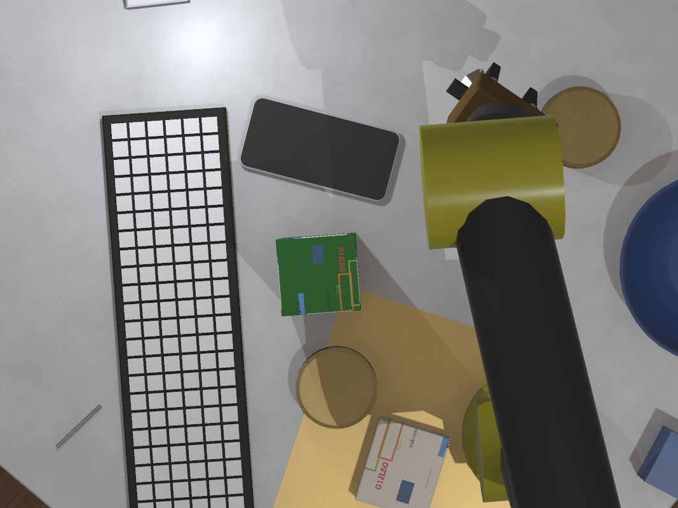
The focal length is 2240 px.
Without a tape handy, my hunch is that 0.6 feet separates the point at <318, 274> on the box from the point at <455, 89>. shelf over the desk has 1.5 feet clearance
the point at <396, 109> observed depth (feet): 7.7
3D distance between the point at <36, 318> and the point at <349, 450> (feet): 1.2
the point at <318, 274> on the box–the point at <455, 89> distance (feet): 0.7
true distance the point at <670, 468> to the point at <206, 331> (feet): 1.6
